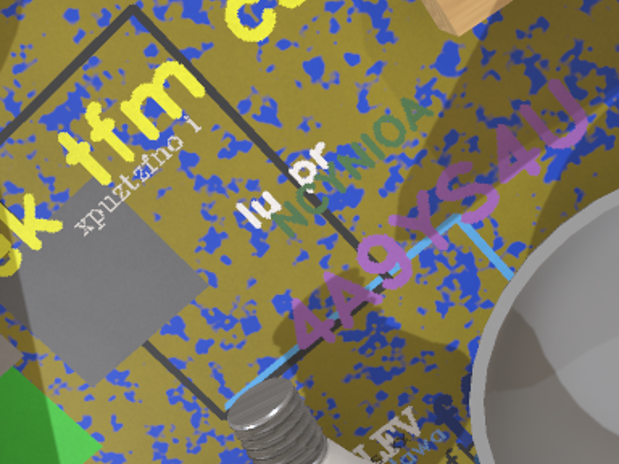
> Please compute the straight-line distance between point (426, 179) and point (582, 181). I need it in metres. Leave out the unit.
0.034
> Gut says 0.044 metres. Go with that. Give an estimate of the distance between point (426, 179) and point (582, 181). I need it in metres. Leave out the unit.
0.034
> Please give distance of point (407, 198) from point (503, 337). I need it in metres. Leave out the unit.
0.036
